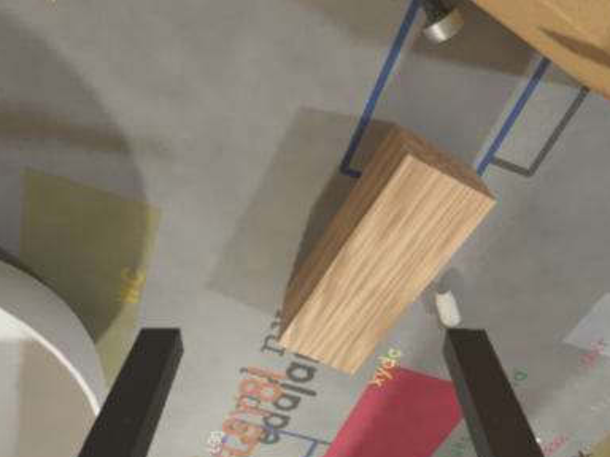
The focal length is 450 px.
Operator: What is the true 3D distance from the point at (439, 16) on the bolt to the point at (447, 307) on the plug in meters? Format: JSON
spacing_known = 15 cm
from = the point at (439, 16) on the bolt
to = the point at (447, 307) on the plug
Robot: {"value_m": 0.15}
